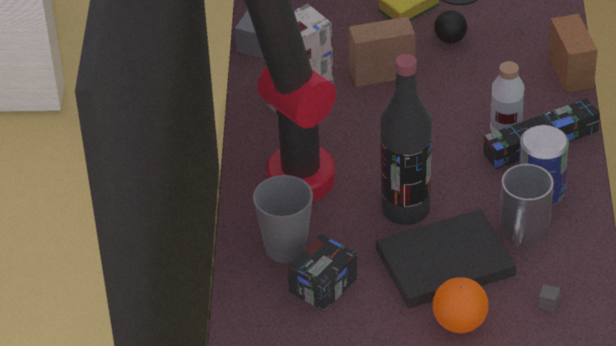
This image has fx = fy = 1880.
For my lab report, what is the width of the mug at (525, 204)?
0.08 metres
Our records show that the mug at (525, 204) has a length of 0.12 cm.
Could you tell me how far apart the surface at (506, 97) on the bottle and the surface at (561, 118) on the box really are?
0.1 metres
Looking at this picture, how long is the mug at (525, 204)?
It looks closer to 0.12 metres, so I'd double-check that 0.12 cm.
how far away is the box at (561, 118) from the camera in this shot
3 metres
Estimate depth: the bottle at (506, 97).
2.96 metres
